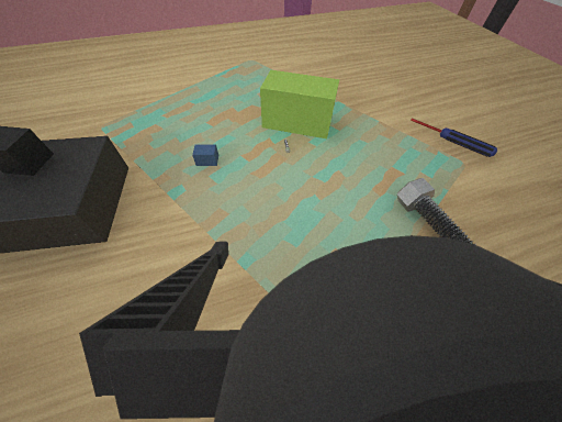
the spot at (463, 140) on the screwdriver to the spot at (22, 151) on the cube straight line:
491 millimetres.
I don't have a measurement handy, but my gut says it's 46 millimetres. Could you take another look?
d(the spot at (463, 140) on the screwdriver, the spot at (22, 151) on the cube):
491 millimetres.
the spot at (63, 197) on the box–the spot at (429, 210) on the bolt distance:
345 millimetres.
